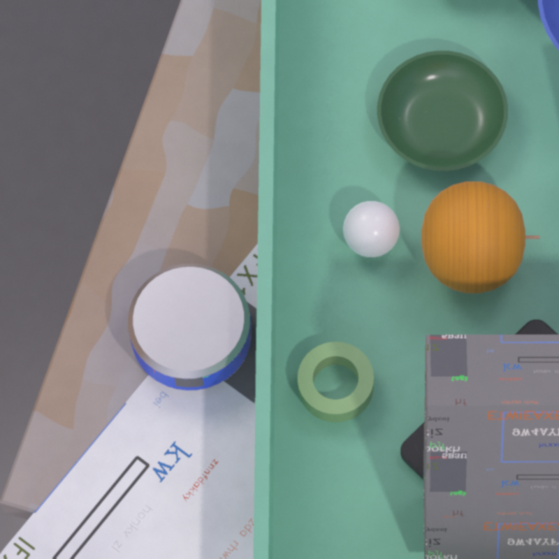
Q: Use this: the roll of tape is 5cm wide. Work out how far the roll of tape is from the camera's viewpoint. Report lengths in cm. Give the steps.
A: Real span ~ 5.0 cm (from the question)
Edges: (298, 382), (373, 382)
Span in the image = 373 - 298 = 75 px
Focal length ~ 2970 px
Depth = focal length * real span / span in the image = 2970 * 5.0 / 75 = 198.0 cm
